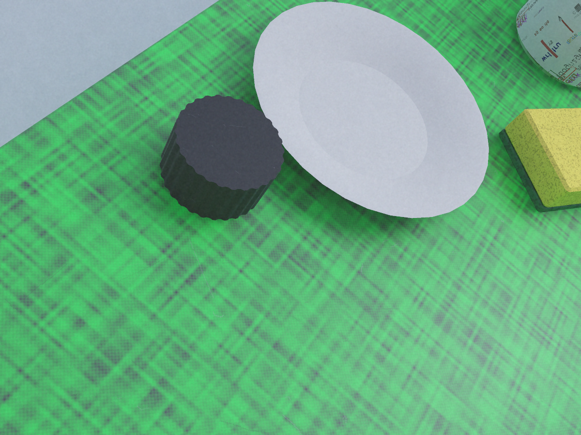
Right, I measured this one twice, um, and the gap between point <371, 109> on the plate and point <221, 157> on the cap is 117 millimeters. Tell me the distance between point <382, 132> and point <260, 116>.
Roughly 87 millimeters.
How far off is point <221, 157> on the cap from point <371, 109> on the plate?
117 millimeters.
